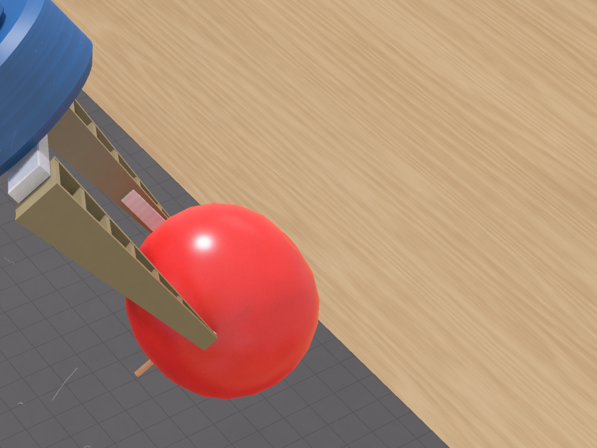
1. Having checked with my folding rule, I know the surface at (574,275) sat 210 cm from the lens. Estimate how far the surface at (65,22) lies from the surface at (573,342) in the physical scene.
In the real scene, the surface at (573,342) and the surface at (65,22) are separated by 153.7 cm, point to point.
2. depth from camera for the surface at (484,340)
The distance between the lens and the surface at (484,340) is 200.3 cm.
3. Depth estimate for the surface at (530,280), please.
In camera coordinates, the surface at (530,280) has a depth of 208.9 cm.
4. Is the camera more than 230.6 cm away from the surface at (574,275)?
no
